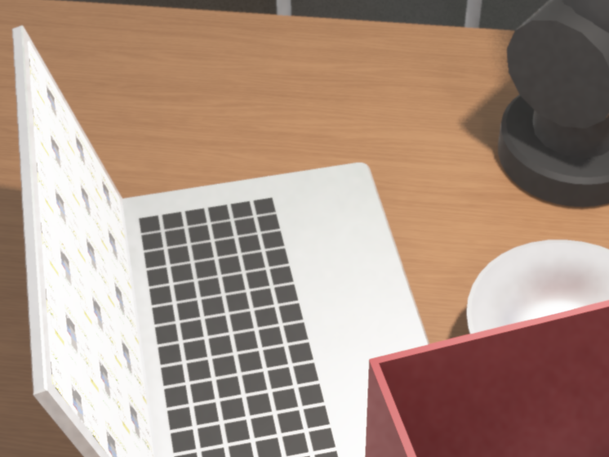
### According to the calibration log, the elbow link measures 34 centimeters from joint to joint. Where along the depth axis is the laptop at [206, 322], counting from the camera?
90.9 centimeters

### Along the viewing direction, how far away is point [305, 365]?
88.1 centimeters

